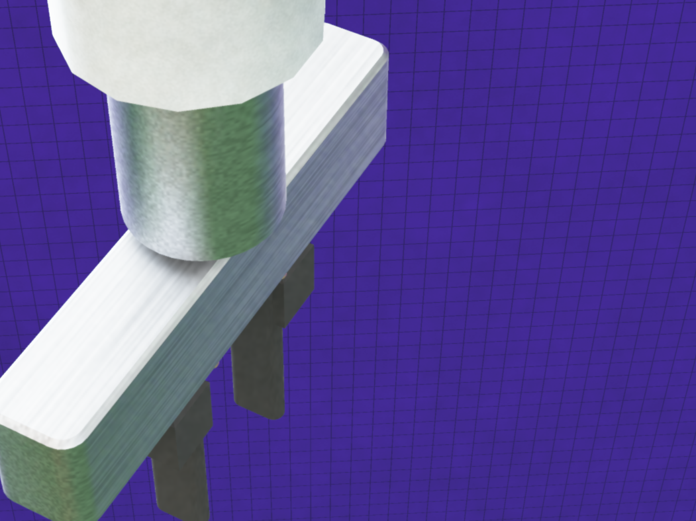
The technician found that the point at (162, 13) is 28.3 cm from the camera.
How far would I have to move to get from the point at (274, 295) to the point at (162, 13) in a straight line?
~11.3 cm.

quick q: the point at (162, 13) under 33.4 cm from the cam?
Yes.

